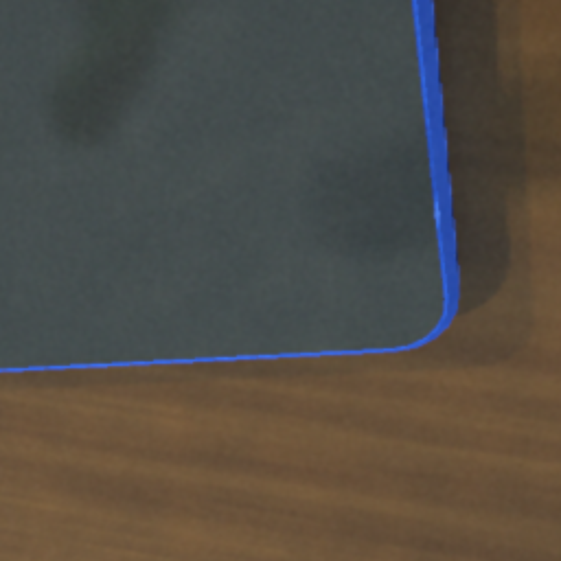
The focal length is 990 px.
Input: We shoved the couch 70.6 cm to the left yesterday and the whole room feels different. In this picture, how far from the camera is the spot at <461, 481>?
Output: The depth at the spot at <461, 481> is 17.1 cm.
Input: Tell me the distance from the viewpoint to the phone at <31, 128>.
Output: The phone at <31, 128> has a depth from the camera of 13.2 cm.
